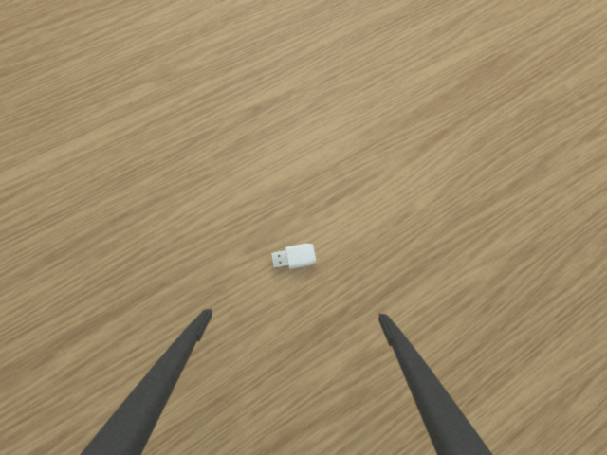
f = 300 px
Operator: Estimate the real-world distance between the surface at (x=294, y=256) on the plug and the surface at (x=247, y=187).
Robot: ~74 mm.
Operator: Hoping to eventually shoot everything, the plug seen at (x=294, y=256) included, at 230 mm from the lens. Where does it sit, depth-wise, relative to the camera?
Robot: ~236 mm.
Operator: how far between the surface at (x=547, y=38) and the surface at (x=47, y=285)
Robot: ~521 mm.
